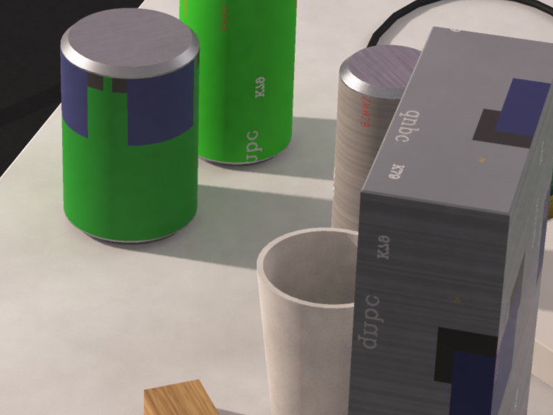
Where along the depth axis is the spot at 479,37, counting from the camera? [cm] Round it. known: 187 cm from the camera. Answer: 187 cm
